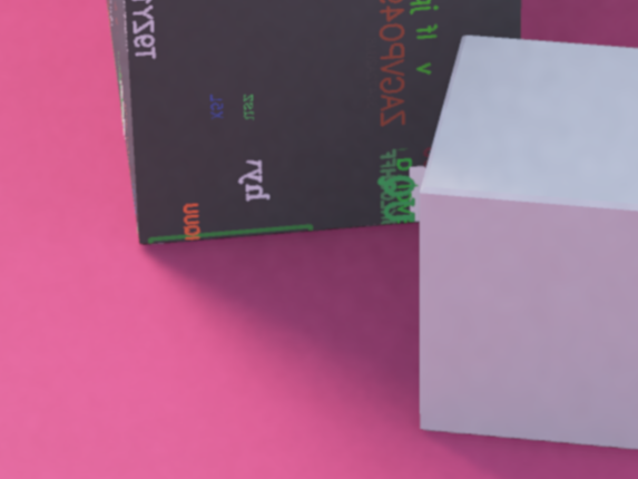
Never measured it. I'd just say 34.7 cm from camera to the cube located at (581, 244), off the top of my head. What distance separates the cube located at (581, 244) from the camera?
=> About 40 cm.
